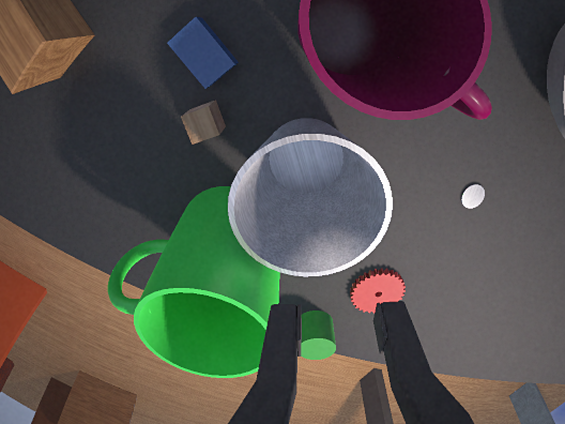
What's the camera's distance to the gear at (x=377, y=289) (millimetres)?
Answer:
276
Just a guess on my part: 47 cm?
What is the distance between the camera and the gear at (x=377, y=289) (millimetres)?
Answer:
276
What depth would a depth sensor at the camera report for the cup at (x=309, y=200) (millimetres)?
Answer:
225
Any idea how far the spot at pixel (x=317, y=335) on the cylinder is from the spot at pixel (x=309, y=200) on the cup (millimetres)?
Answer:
128
